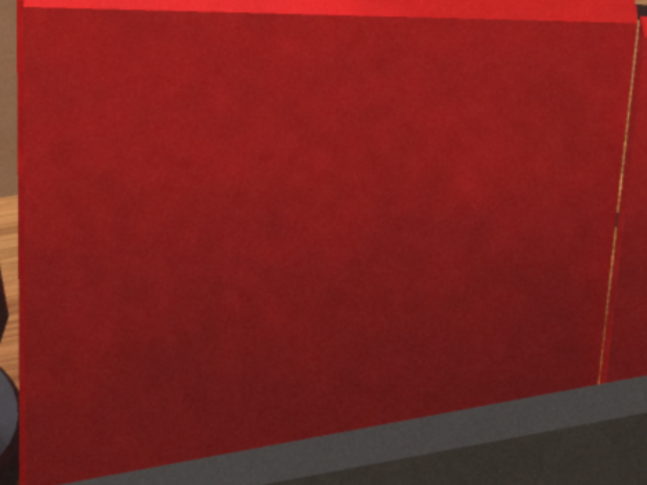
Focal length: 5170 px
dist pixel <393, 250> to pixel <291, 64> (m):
0.13
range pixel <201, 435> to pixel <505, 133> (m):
0.25
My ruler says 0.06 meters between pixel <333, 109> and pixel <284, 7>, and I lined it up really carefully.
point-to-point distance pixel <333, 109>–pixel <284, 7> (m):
0.06
